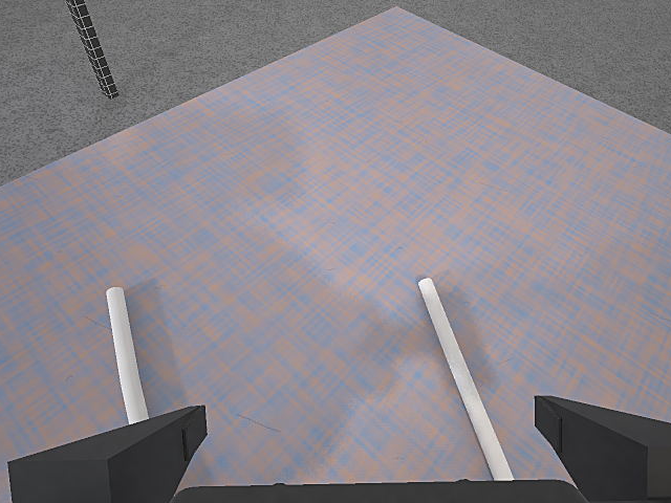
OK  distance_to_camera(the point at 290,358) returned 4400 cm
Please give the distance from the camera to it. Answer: 4400 cm can't be right. It looks like about 17.9 cm.
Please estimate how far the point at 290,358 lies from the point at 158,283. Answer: Roughly 7.3 cm.
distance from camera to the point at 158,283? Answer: The point at 158,283 sits about 19.6 cm away.
